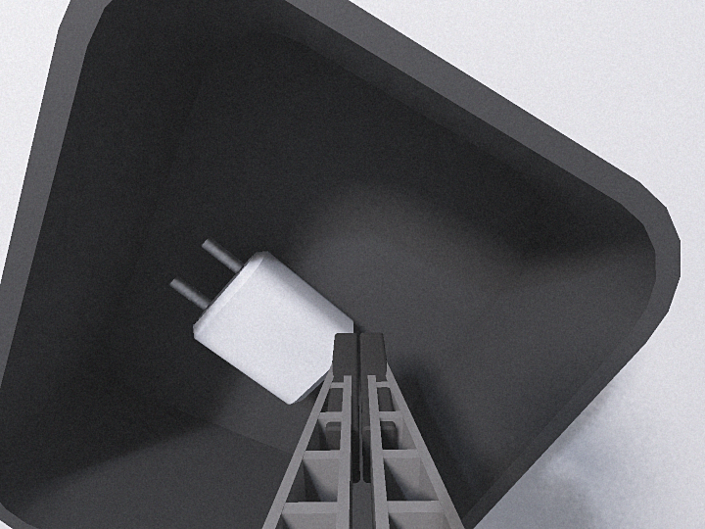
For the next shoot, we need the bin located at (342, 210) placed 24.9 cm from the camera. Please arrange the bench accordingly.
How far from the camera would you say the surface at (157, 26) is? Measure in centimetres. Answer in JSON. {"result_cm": 8.3}
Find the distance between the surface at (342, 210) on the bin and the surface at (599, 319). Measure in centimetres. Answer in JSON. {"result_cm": 8.4}
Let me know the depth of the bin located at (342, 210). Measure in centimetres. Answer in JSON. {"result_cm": 13.8}
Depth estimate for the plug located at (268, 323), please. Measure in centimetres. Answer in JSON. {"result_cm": 12.8}
